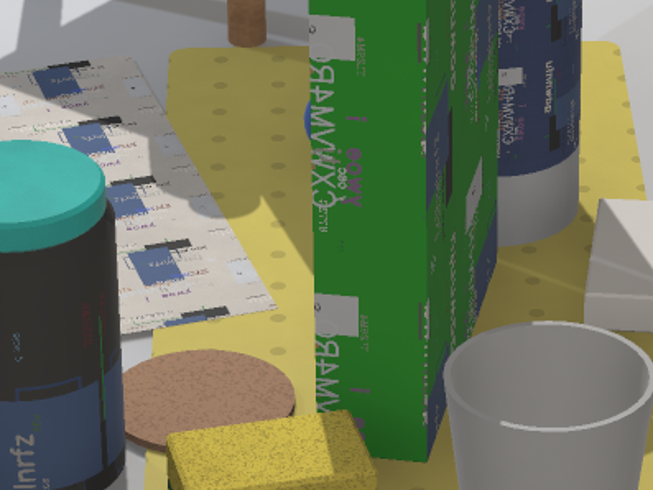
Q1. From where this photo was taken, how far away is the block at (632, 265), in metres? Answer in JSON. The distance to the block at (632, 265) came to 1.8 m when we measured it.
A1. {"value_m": 1.8}

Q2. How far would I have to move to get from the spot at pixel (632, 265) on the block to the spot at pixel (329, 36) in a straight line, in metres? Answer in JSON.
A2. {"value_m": 0.27}

